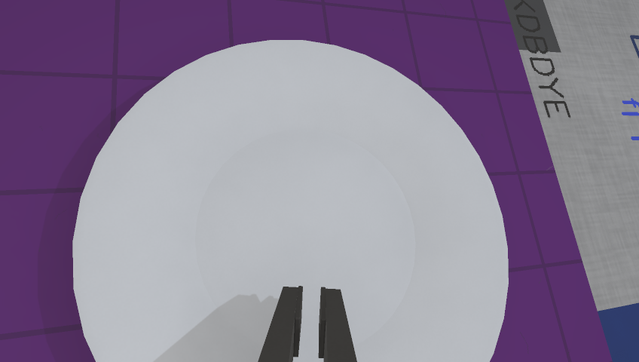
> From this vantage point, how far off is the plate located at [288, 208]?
165 millimeters.
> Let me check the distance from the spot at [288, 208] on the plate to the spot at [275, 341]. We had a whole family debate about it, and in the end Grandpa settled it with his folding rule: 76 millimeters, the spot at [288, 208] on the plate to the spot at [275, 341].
76 millimeters.
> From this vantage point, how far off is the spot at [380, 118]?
200 millimeters.
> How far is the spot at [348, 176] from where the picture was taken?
194 millimeters.
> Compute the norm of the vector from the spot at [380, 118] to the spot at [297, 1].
92 millimeters.
